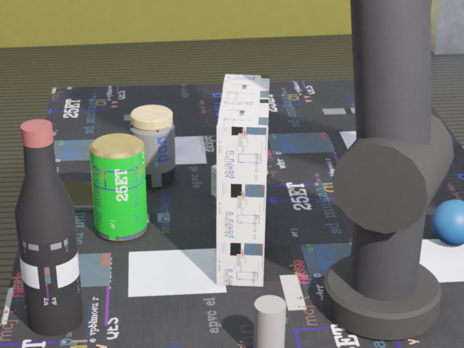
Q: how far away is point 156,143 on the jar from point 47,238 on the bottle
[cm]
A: 33.7 cm
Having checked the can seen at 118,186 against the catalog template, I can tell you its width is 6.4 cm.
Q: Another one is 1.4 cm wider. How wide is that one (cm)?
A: 7.8 cm
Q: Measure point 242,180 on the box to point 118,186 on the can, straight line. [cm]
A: 18.1 cm
